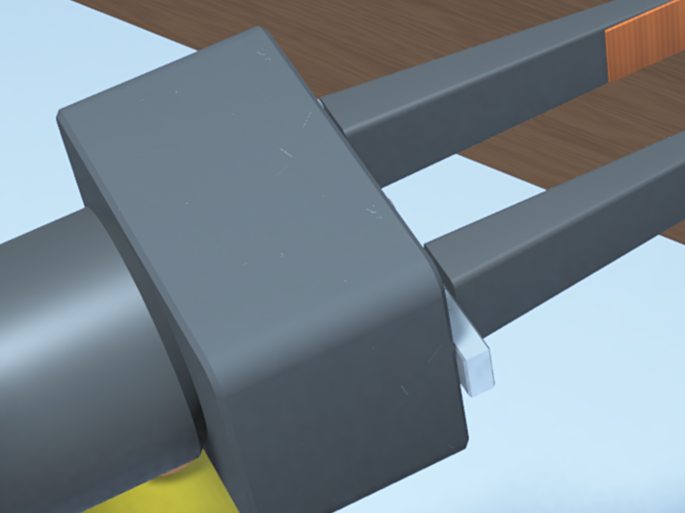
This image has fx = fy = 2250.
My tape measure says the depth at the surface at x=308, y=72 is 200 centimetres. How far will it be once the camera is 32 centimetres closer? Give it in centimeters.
It works out to 168 centimetres.
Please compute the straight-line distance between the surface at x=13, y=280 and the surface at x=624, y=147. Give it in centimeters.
Straight line: 150.9 centimetres.
